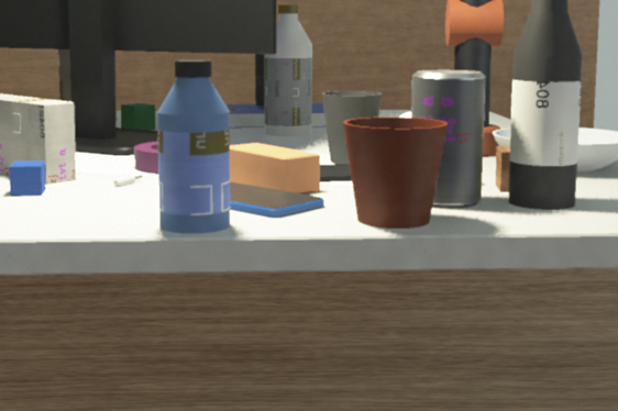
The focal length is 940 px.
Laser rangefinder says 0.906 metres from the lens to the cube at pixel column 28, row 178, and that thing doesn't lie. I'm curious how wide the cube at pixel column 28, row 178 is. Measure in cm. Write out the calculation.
Depth ≈ 90.6 cm (from the question)
Edge pixels: (10, 178), (44, 178)
Span in the image = 44 - 10 = 34 px
Physical span = depth * span in the image / focal length = 90.6 * 34 / 940 = 3.3 cm
